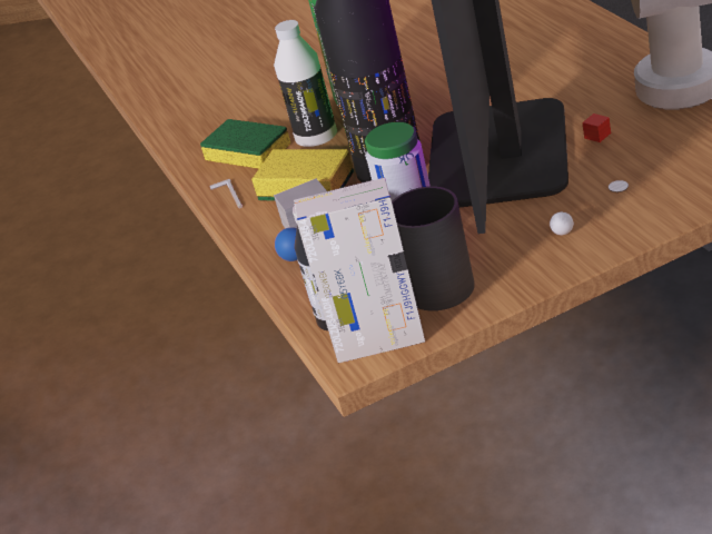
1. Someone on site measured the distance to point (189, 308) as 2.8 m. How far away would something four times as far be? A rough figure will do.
11.2 m
